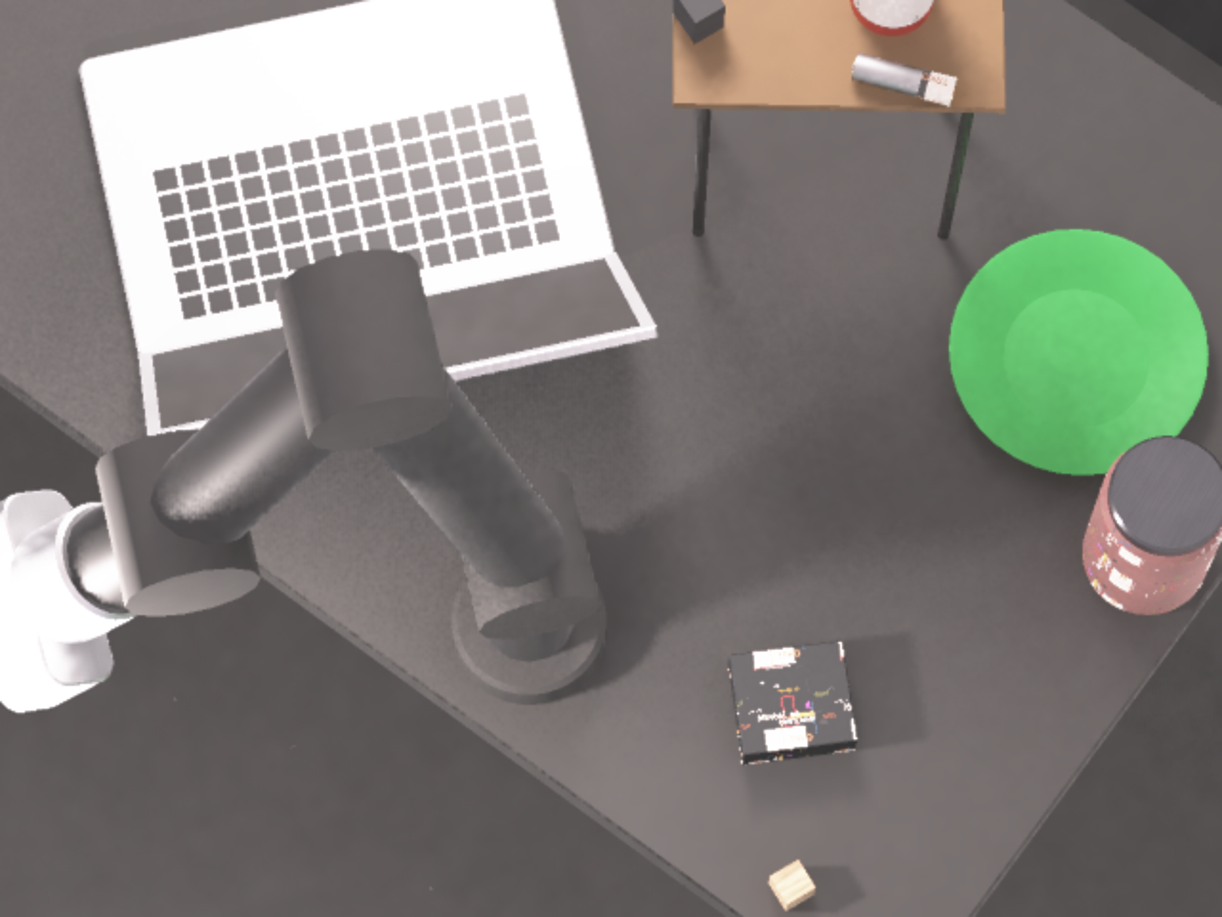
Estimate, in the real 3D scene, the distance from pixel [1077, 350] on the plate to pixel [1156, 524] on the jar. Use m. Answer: The distance is about 0.22 m.
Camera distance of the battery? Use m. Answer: Roughly 2.93 m from the viewpoint.
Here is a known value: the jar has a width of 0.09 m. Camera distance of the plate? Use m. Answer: 3.41 m from the camera.
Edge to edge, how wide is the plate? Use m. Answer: 0.19 m wide.
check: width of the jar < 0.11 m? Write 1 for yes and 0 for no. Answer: 1
